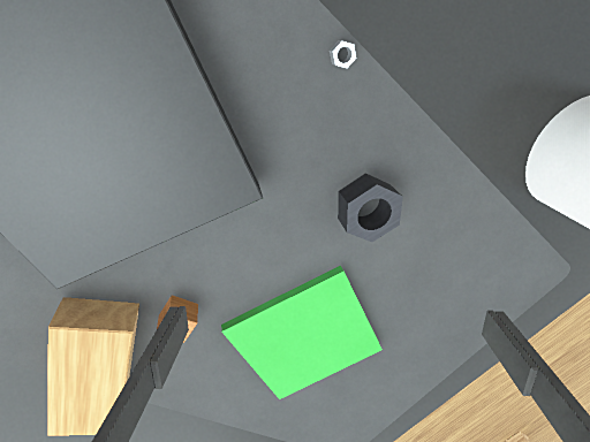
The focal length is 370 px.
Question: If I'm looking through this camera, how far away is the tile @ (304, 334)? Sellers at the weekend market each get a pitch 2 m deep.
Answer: 0.306 m

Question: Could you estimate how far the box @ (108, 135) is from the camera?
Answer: 0.184 m

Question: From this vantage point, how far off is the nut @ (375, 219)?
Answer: 0.262 m

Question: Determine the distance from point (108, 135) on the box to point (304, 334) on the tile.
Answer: 0.21 m

